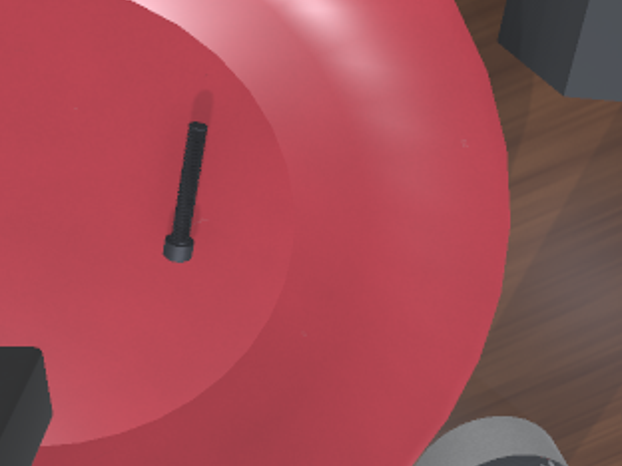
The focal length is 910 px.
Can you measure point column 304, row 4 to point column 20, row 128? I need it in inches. approximately 2.4 inches
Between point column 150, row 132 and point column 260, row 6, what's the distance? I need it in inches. approximately 1.4 inches
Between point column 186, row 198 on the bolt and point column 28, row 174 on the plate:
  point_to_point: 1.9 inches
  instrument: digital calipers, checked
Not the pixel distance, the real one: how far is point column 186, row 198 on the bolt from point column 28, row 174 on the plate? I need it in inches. 1.9 inches
